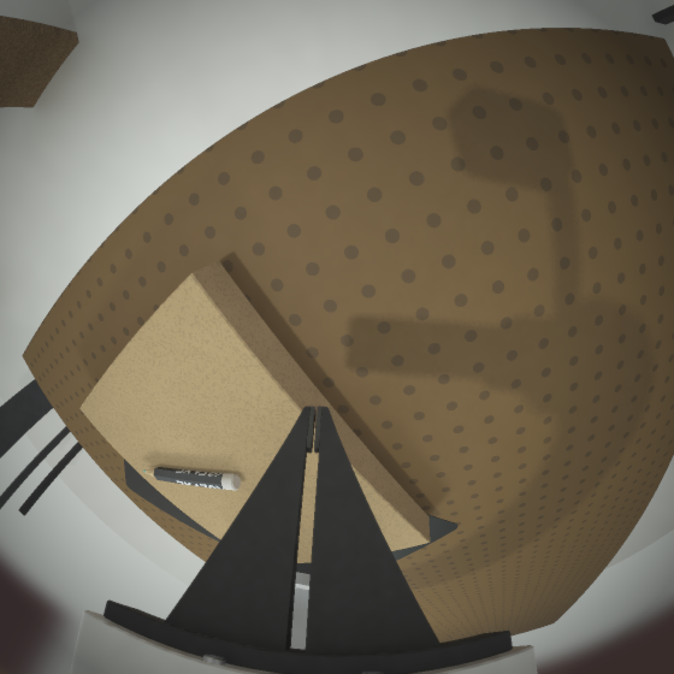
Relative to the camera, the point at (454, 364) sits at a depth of 14.8 centimetres.
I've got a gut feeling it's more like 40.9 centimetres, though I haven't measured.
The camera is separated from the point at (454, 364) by 14.8 centimetres.
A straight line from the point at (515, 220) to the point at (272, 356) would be 13.1 centimetres long.
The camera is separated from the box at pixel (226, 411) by 14.9 centimetres.
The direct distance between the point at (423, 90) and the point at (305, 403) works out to 15.6 centimetres.
